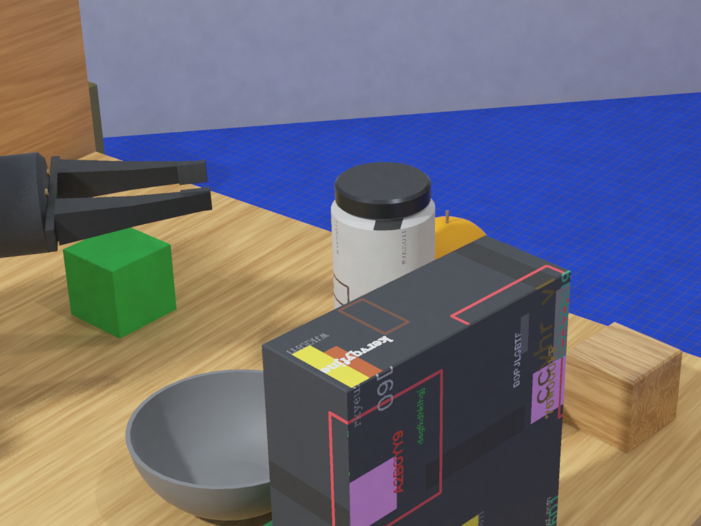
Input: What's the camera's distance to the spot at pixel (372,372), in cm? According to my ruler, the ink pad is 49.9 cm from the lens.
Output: 66.8 cm
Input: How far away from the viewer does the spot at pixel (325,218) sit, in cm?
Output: 322.7 cm
